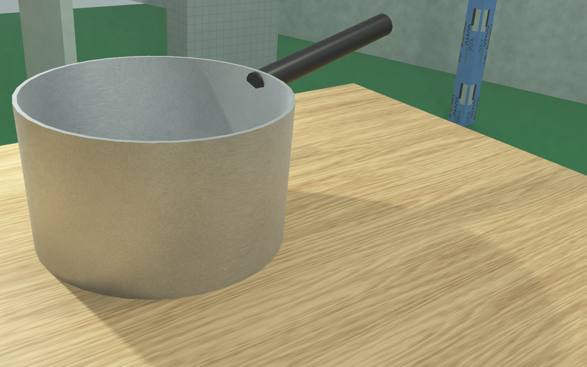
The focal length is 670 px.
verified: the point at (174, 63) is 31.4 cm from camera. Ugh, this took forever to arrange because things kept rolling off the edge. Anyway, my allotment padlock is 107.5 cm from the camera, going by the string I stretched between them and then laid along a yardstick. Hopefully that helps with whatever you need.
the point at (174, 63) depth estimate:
31.4 cm.
